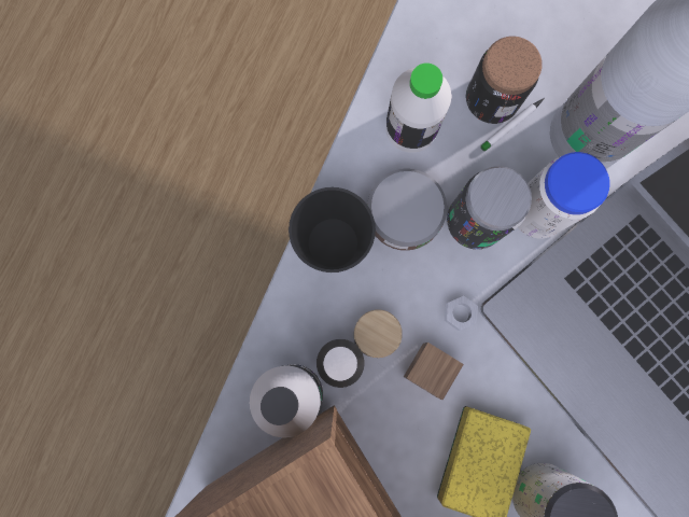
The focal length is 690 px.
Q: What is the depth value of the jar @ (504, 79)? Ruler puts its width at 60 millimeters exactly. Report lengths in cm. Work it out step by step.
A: Actual size ≈ 6.0 cm (from the question)
Opposite edges: (477, 66), (530, 93)
Size in the image = √((530 − 477)² + (93 − 66)²) = 59 px
Depth = focal length × actual size / size in the image = 690 × 6.0 / 59 = 70.2 cm
